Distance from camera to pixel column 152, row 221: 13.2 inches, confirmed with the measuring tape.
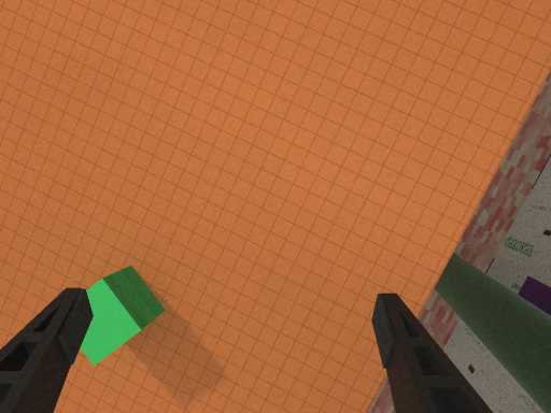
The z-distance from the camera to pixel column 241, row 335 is 13.1 inches.
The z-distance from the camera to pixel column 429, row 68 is 11.9 inches.
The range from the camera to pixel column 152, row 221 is 13.2 inches.
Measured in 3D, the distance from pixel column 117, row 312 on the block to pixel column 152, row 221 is 2.8 inches.
